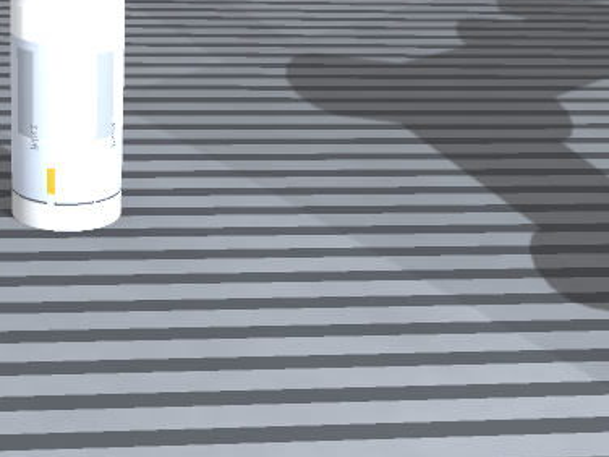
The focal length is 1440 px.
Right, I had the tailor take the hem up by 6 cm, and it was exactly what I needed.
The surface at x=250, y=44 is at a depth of 121.1 cm.
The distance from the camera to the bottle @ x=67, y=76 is 75.8 cm.
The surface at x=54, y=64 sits 75.5 cm from the camera.
